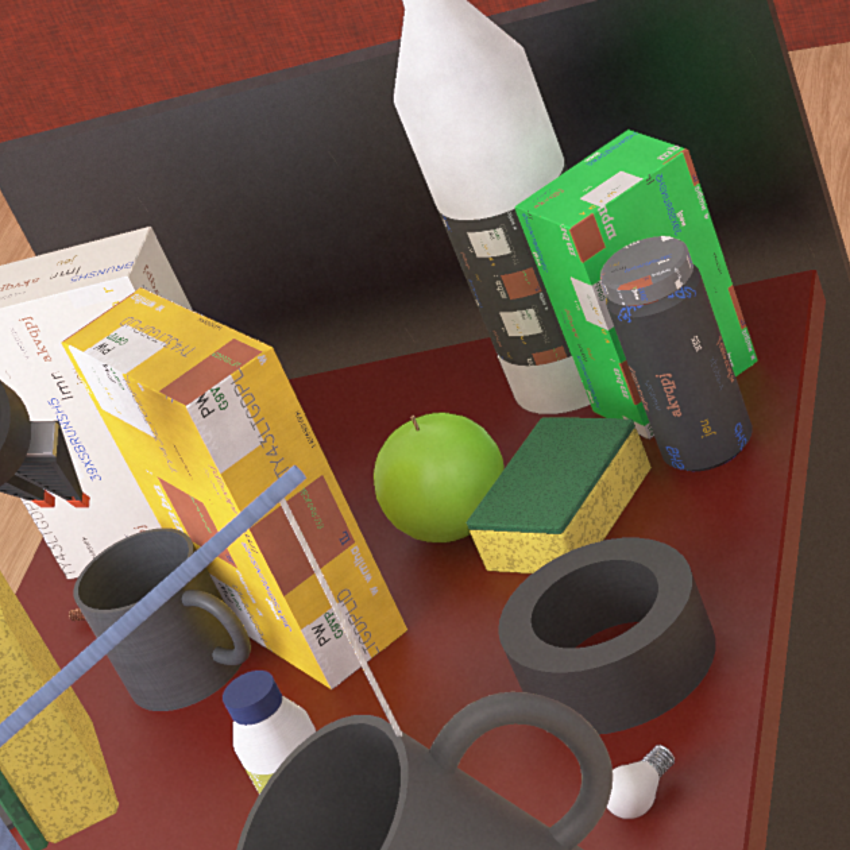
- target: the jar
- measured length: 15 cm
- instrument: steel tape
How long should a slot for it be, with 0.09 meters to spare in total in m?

0.24 meters

